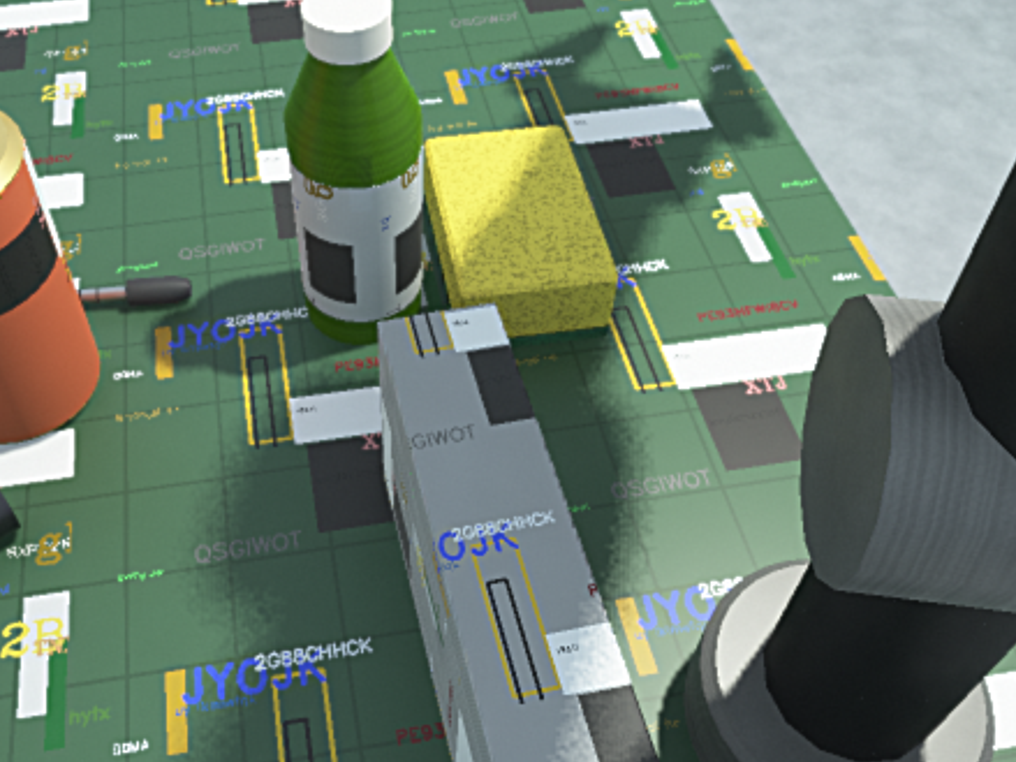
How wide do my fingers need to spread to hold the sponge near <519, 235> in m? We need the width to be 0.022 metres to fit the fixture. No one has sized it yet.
0.068 metres
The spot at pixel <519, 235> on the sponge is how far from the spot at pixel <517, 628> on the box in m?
0.207 metres
